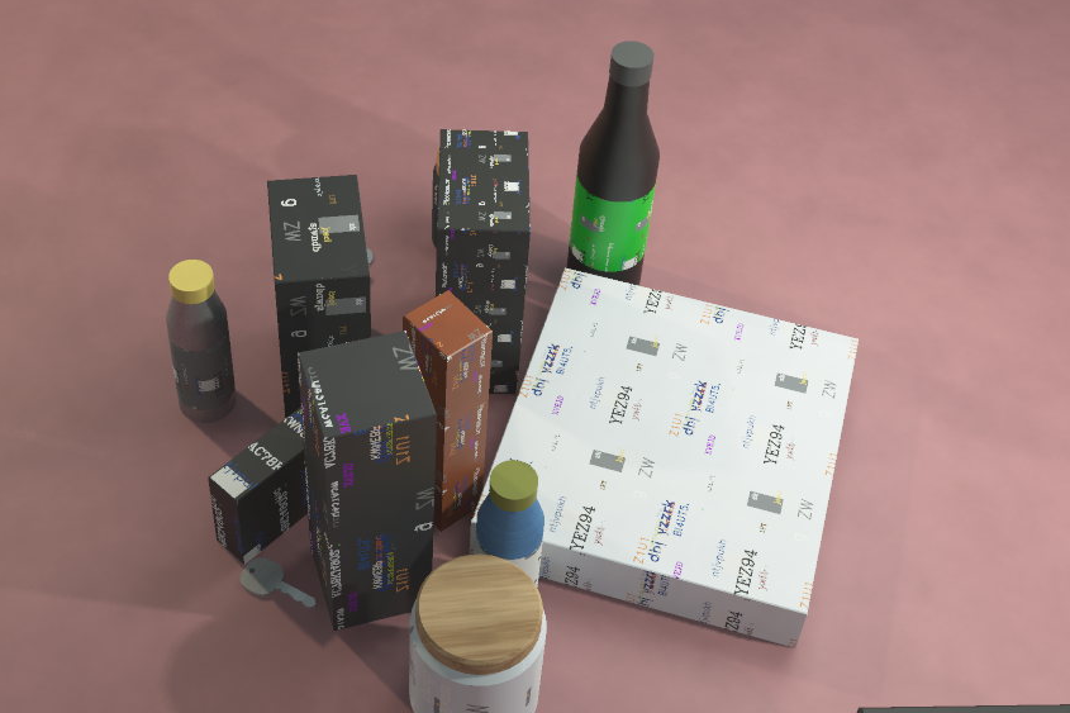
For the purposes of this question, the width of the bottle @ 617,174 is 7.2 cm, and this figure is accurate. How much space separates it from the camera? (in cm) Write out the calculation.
True size ≈ 7.2 cm (given)
Edge pixels: (578, 155), (657, 166)
Apparent size = √((657 − 578)² + (166 − 155)²) = 80 px
Focal length ≈ 1640 px
Distance = focal length × true size / apparent size = 1640 × 7.2 / 80 = 147.6 cm
